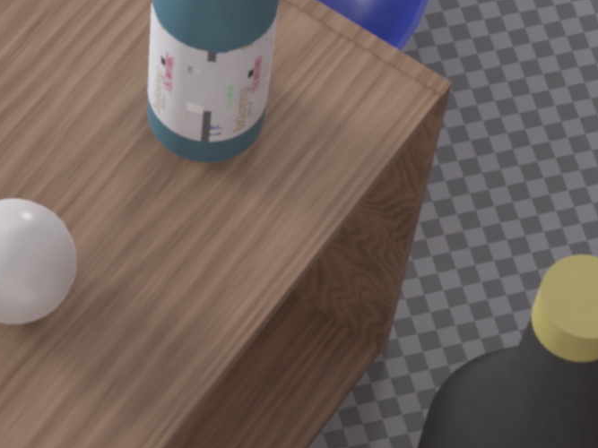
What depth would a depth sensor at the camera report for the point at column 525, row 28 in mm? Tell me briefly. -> The point at column 525, row 28 has a depth from the camera of 1184 mm.
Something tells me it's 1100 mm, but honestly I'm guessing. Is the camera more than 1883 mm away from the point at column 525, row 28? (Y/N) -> N.
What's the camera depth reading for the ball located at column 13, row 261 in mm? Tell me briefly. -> The ball located at column 13, row 261 has a depth from the camera of 806 mm.
